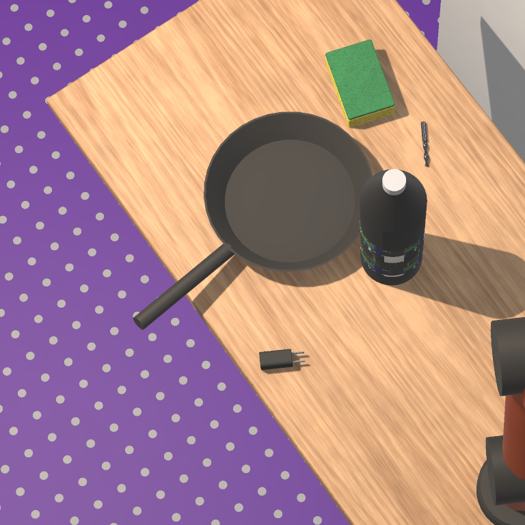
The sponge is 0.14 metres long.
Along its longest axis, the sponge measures 0.14 metres.
